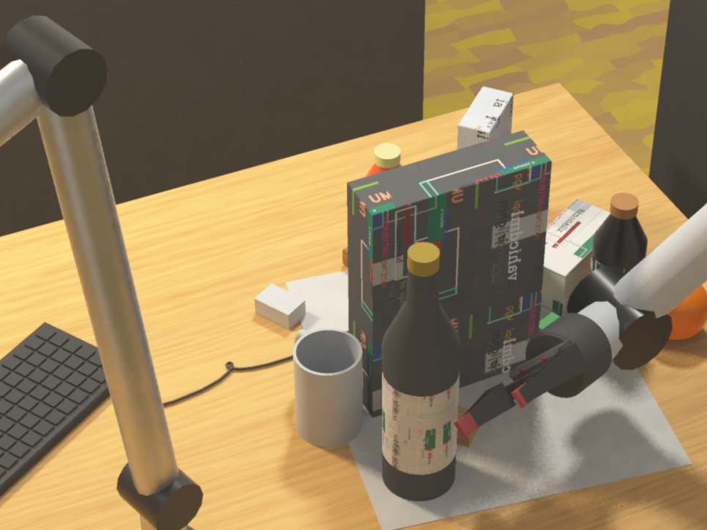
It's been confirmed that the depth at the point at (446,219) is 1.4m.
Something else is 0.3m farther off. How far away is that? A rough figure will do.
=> 1.7m
